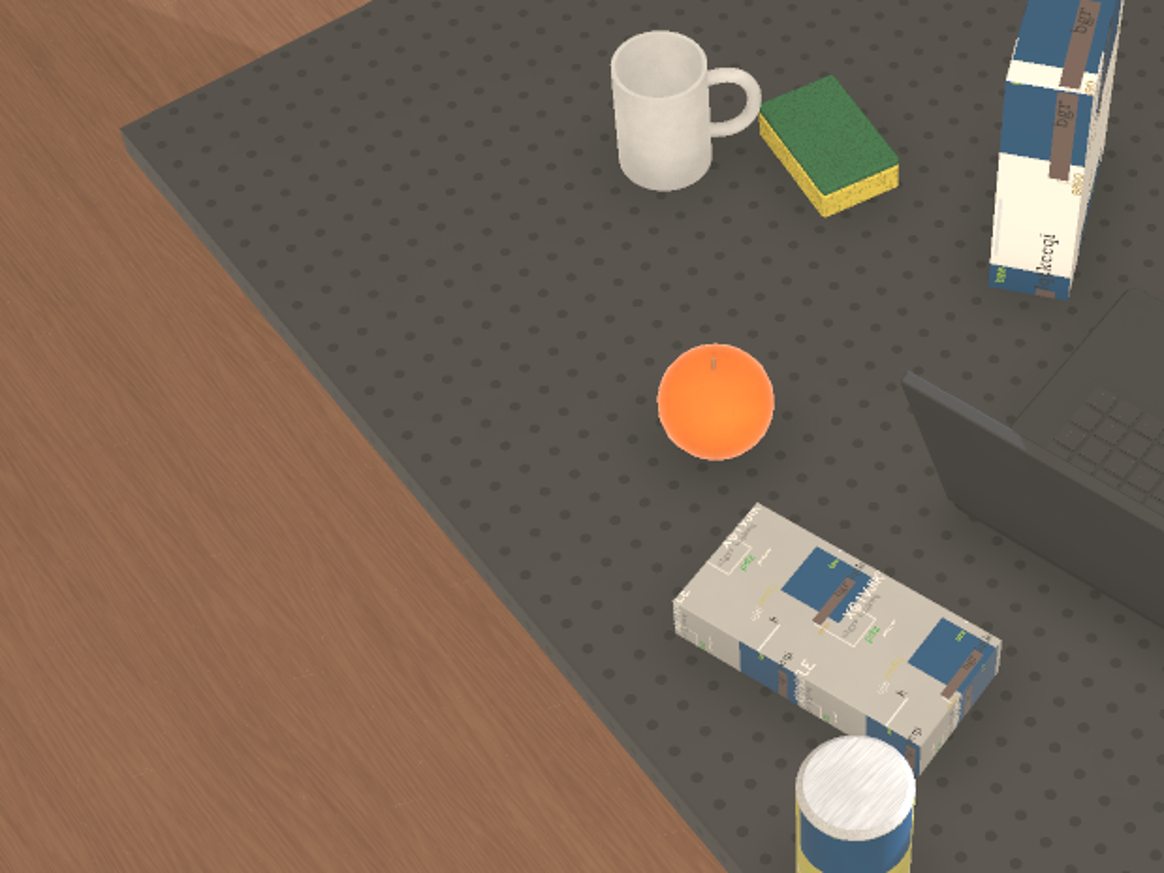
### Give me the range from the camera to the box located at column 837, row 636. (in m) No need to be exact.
~1.6m

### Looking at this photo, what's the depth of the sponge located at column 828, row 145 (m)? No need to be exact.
~1.8m

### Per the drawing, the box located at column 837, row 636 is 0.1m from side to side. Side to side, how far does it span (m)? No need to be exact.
0.1m

